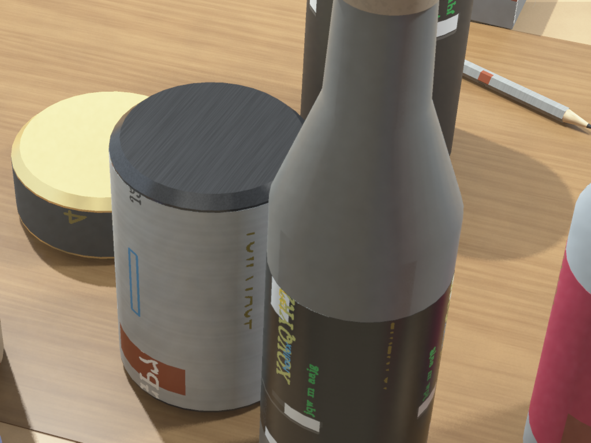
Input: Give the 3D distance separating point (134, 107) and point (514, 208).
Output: 21.4 cm
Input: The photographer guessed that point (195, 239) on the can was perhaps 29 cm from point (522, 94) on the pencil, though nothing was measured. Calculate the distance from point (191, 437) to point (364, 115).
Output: 19.2 cm
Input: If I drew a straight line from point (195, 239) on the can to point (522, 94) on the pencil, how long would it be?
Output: 27.9 cm
